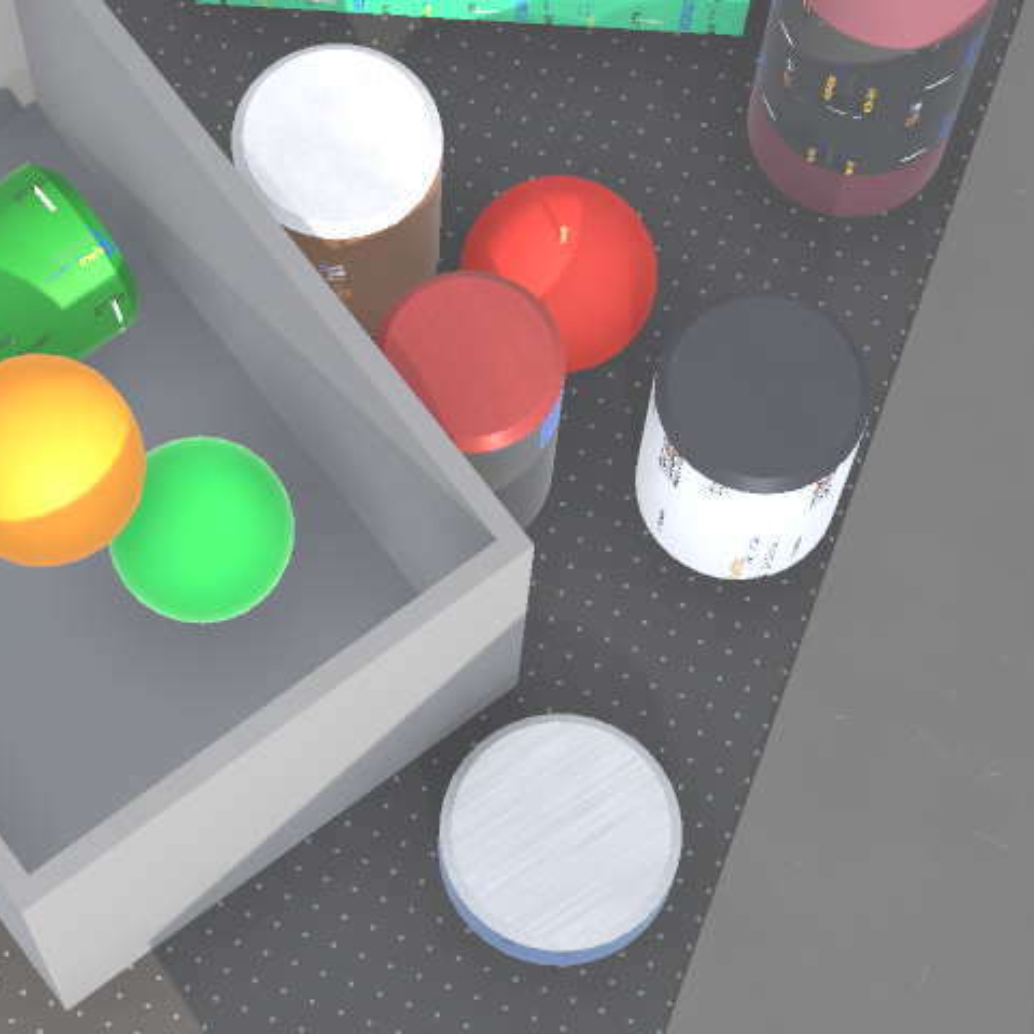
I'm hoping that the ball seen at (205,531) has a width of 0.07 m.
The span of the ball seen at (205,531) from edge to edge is 0.06 m.
